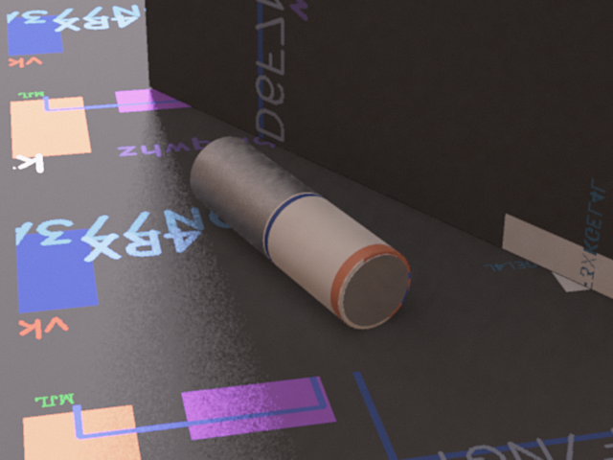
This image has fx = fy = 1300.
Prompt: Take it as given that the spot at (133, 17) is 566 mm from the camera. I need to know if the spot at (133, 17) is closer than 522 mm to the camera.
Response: Nope.

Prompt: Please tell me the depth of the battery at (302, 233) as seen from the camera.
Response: 356 mm.

